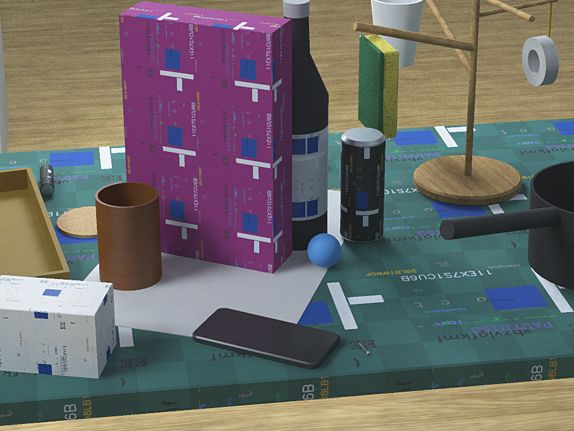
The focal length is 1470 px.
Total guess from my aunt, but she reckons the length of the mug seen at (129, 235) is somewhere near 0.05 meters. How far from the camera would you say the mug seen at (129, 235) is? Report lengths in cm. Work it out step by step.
True size ≈ 12.6 cm
Opposite edges: (126, 181), (130, 289)
Size in the image = √((130 - 126)² + (289 - 181)²) = 108 px
Distance from the camera = focal length · true size / size in the image = 1470 · 12.6 / 108 = 171.5 cm
